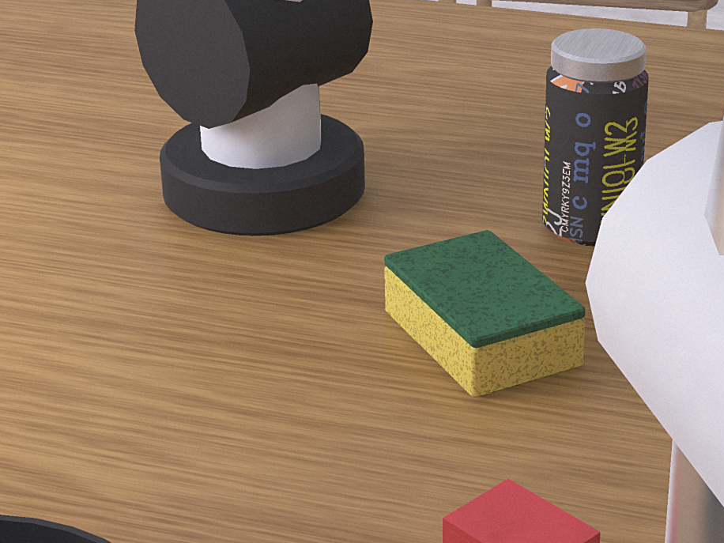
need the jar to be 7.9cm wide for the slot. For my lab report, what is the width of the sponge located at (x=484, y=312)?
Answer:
7.7cm
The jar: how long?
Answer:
13cm
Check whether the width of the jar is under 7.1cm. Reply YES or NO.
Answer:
YES
